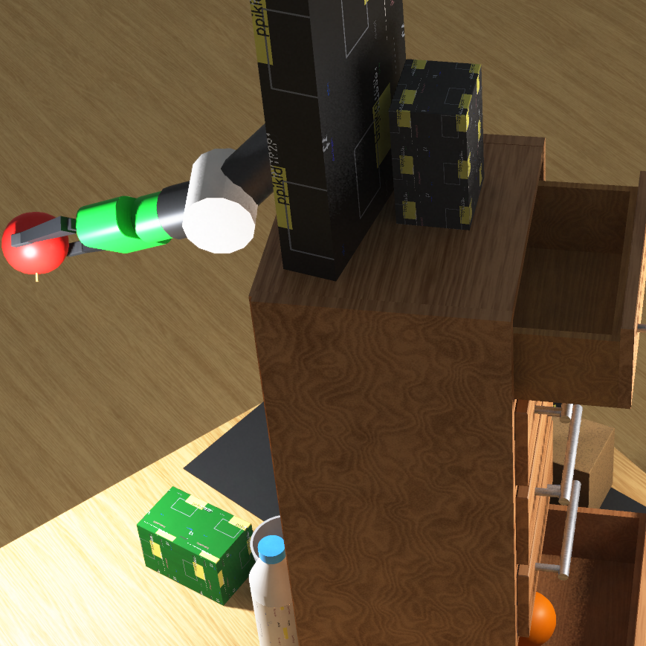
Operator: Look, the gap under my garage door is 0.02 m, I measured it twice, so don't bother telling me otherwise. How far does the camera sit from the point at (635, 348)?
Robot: The depth is 1.69 m.
